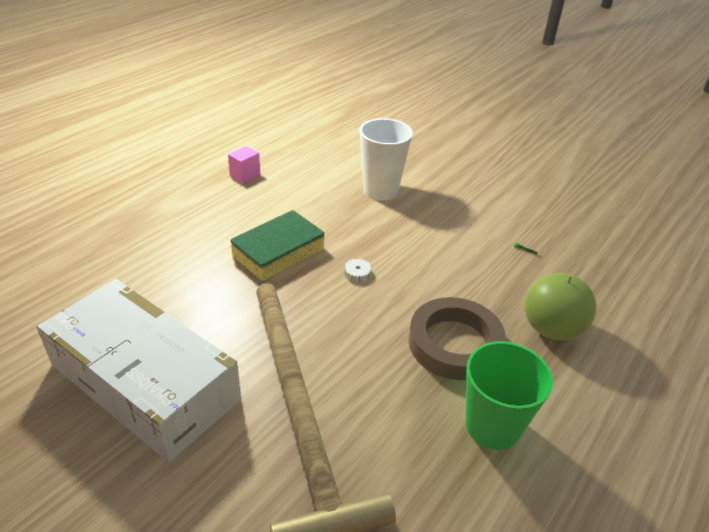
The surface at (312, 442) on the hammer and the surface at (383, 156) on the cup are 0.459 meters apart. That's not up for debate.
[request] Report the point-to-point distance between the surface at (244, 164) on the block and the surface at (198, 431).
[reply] About 0.474 meters
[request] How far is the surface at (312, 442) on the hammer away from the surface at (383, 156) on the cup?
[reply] 0.459 meters
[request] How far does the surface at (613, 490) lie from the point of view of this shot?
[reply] About 0.619 meters
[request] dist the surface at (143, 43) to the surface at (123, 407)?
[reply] About 1.044 meters
